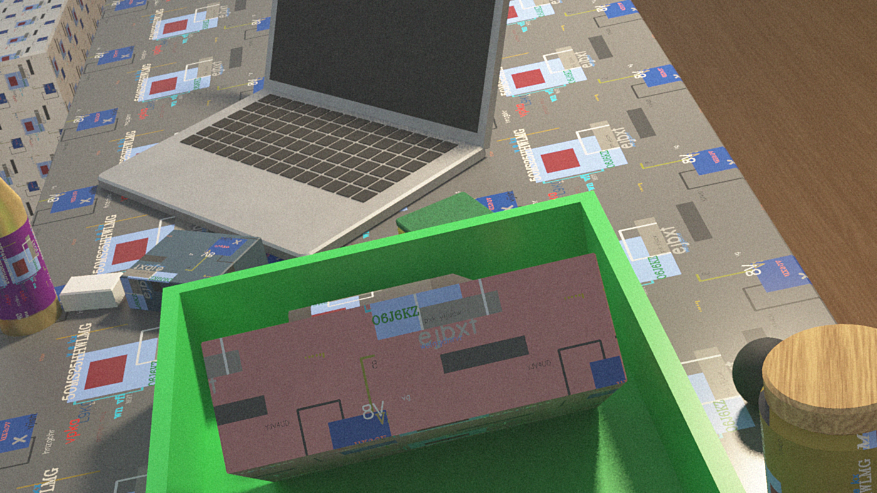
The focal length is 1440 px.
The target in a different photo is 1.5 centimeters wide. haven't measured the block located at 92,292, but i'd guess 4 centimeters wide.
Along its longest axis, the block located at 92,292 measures 5 centimeters.
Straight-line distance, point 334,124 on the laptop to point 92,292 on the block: 30 centimeters.
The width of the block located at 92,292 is 3 centimeters.
